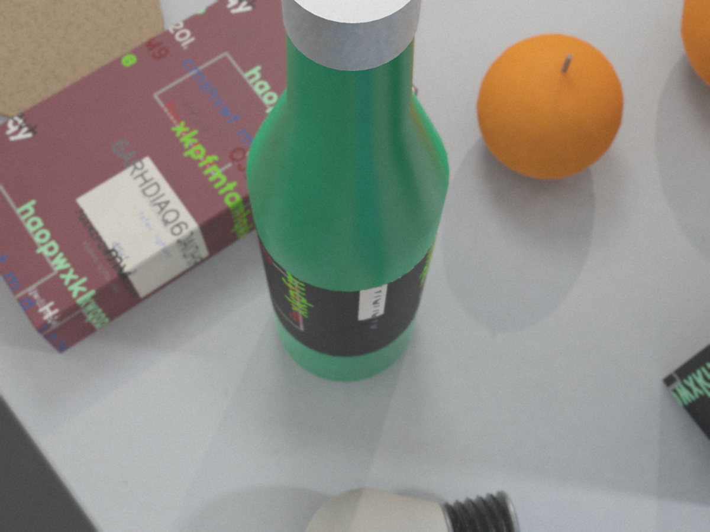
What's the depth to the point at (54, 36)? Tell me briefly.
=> It's roughly 448 millimeters from the lens.
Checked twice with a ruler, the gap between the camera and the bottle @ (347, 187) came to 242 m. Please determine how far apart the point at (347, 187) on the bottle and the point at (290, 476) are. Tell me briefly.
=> 175 millimeters or so.
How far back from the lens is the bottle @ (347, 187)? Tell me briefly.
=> About 242 millimeters, going by the photo. Is 242 m a typo?
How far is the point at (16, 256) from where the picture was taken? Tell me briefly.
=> The depth is 373 millimeters.
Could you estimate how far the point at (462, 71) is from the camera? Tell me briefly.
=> The depth is 449 millimeters.
